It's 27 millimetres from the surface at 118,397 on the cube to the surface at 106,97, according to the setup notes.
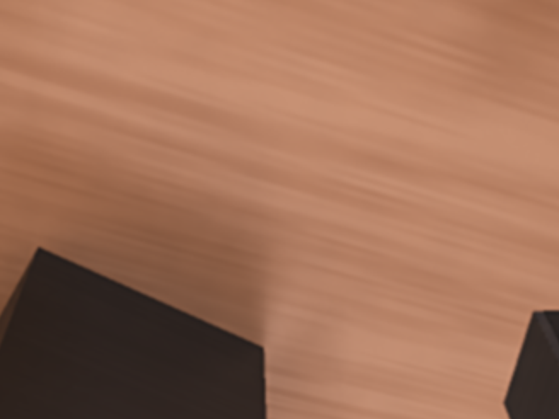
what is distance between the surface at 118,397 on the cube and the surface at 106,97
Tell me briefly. Using the given value, 27 millimetres.
